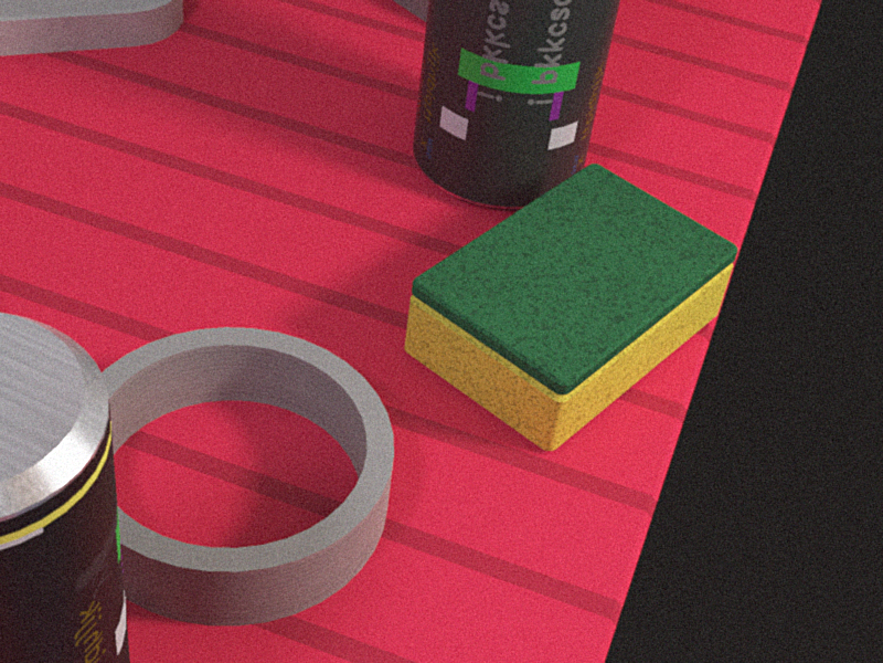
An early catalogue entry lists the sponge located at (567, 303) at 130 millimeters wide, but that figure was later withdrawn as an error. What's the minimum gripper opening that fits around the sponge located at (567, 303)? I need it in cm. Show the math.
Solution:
Distance ≈ 46.2 cm
Edge pixels: (505, 220), (638, 380)
Apparent span = √((638 - 505)² + (380 - 220)²) = 208 px
Focal length ≈ 1410 px
Actual span = distance × apparent span / focal length = 46.2 × 208 / 1410 = 6.8 cm
